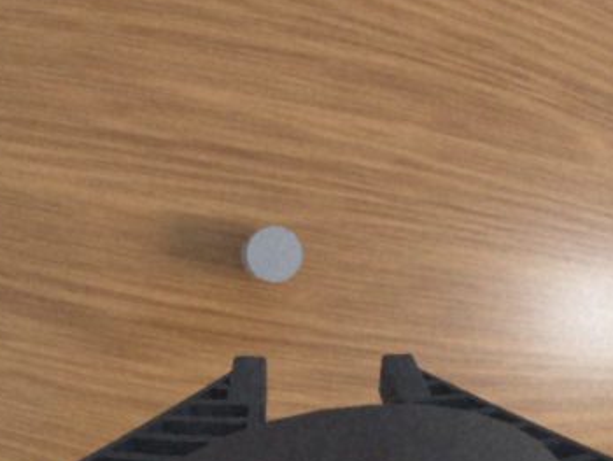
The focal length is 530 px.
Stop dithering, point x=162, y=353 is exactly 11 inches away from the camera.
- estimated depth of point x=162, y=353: 11 inches
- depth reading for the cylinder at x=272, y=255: 10 inches
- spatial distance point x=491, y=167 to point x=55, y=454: 13 inches
